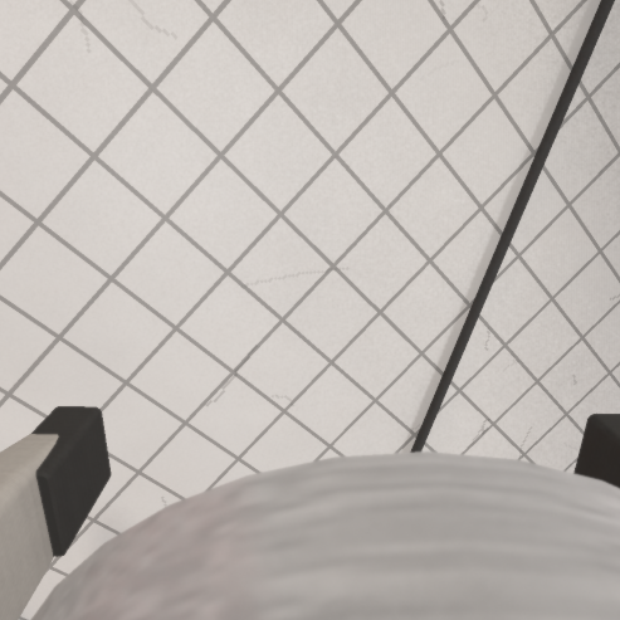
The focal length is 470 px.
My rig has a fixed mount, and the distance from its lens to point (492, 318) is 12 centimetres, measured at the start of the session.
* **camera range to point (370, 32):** 9 centimetres.
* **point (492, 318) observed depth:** 12 centimetres.
